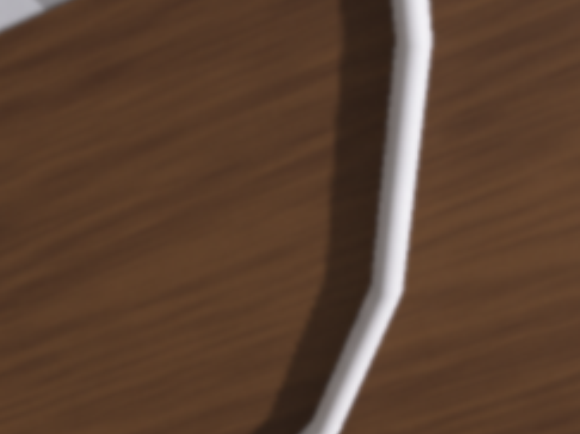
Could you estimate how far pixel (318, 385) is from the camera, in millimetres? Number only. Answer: 210
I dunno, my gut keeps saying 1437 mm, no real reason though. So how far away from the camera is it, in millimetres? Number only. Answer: 210
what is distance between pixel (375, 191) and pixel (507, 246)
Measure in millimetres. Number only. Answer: 26
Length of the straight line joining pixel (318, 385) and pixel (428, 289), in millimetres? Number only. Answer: 30
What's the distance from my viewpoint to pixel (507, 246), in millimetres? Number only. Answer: 191
